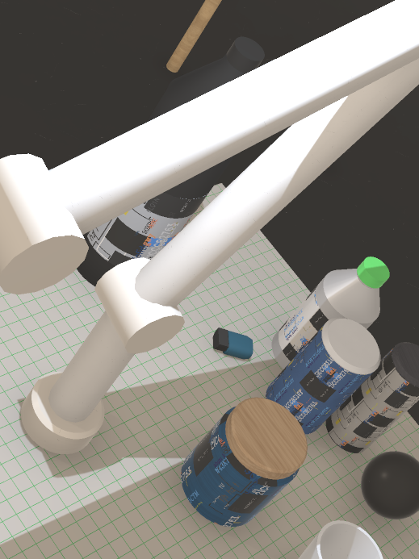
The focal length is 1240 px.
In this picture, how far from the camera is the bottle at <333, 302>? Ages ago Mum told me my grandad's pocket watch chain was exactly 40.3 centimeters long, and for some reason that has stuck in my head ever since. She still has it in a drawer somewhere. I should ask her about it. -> approx. 125 centimeters
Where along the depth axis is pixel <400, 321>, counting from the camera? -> approx. 243.8 centimeters
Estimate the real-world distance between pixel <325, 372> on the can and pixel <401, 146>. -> approx. 169.6 centimeters
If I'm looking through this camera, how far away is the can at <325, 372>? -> approx. 120.1 centimeters
